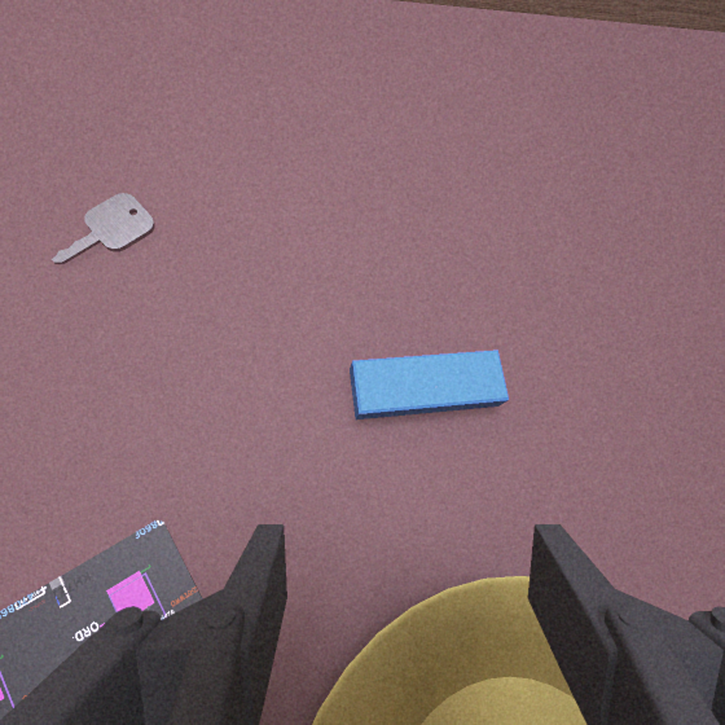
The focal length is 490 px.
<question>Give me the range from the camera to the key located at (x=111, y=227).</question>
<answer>9.8 inches.</answer>
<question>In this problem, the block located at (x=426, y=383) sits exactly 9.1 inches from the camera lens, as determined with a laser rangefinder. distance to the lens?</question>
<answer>9.1 inches.</answer>
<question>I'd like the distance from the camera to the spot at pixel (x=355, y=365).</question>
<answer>9 inches.</answer>
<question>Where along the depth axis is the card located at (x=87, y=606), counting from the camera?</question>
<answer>7.7 inches.</answer>
